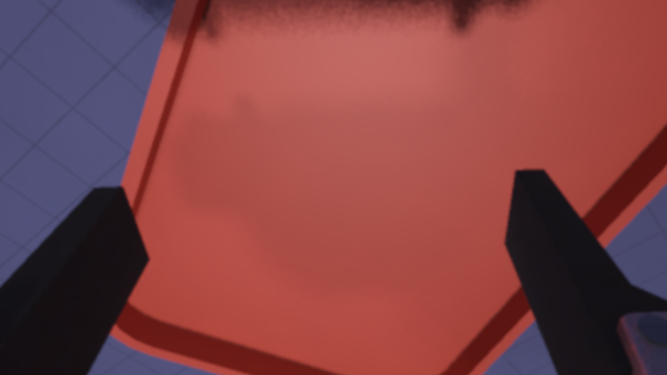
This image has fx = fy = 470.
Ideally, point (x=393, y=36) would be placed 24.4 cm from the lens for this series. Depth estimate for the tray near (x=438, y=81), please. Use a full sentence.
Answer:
Seen from the camera, the tray near (x=438, y=81) lies at a depth of 18 cm.
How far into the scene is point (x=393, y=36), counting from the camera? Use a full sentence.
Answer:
Seen from the camera, point (x=393, y=36) lies at a depth of 17.2 cm.
